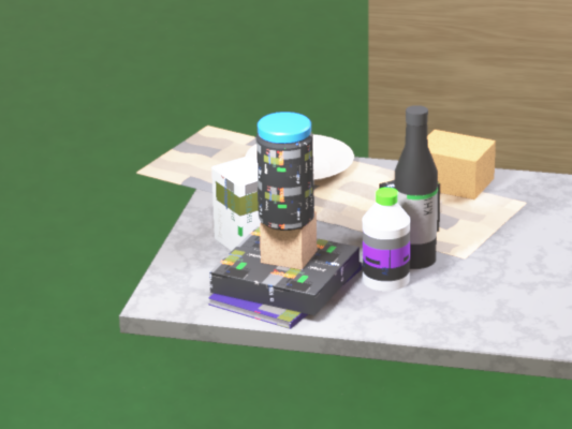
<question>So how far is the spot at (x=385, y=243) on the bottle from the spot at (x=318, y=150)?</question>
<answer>Taking depth into account, the spot at (x=385, y=243) on the bottle and the spot at (x=318, y=150) are 0.45 m apart.</answer>
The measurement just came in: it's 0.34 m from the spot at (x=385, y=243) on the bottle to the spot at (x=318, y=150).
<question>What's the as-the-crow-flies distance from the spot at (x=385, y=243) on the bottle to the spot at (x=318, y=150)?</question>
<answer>The direct distance between the spot at (x=385, y=243) on the bottle and the spot at (x=318, y=150) works out to 0.34 m.</answer>
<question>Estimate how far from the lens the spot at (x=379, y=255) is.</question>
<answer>Seen from the camera, the spot at (x=379, y=255) lies at a depth of 2.03 m.</answer>
